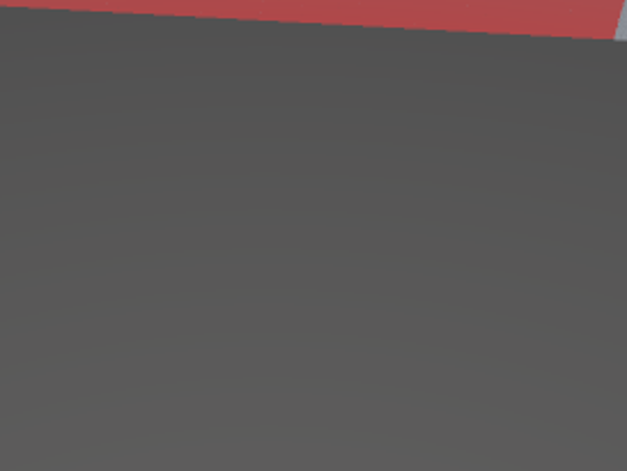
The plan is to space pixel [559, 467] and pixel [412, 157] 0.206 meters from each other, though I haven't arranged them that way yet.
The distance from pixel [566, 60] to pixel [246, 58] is 0.199 meters.
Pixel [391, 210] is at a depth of 0.363 meters.
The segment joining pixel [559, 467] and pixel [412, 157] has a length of 0.191 meters.
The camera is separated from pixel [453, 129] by 0.43 meters.
